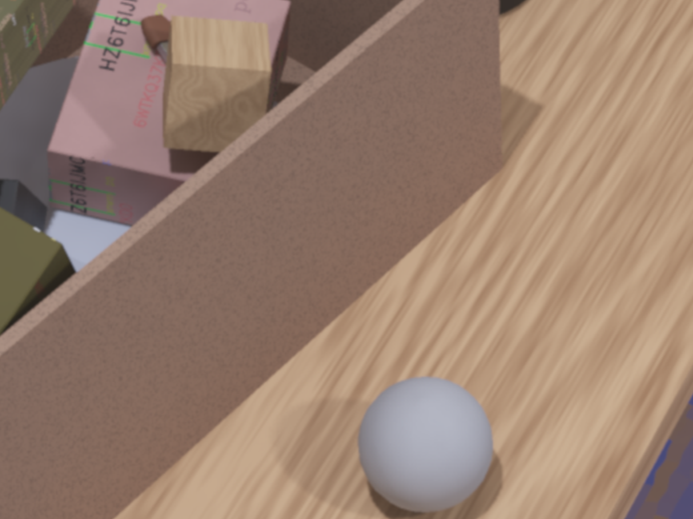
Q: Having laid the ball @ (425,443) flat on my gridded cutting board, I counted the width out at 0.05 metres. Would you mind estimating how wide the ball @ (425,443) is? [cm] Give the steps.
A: True size = 5.0 cm (your figure)
There's nothing to calculate: the width is 5.0 cm.
